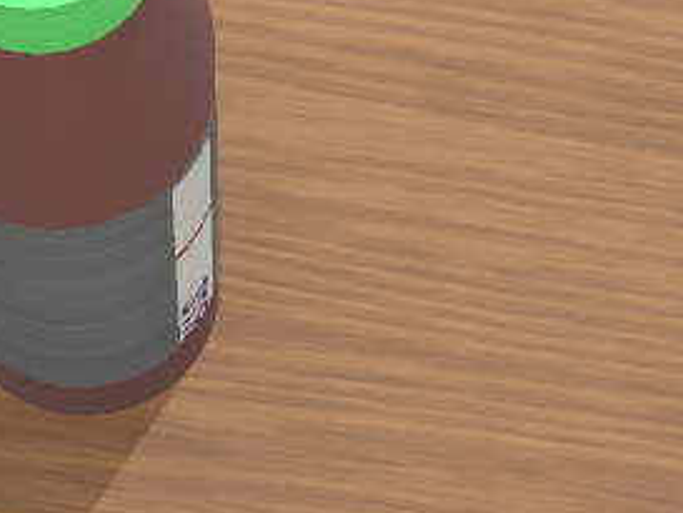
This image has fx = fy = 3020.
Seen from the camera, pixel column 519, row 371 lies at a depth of 49 centimeters.
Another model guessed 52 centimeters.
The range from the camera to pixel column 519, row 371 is 49 centimeters.
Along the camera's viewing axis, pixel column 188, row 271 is 45 centimeters out.
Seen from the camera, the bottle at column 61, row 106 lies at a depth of 39 centimeters.
